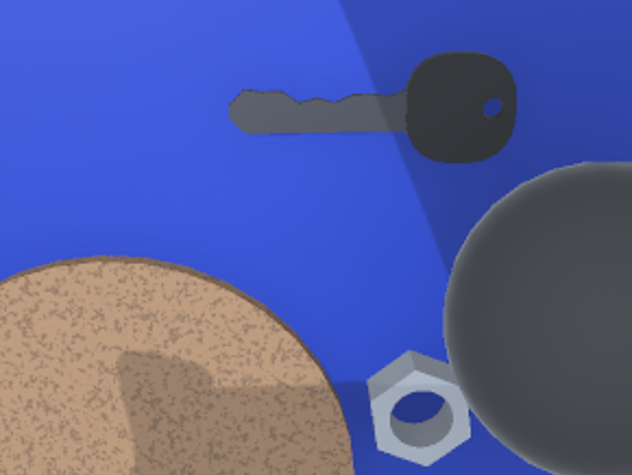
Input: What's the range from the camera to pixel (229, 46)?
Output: about 0.19 metres
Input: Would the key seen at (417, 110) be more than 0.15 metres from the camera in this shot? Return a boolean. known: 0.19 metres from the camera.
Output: true
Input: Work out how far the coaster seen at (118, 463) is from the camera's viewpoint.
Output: about 0.21 metres
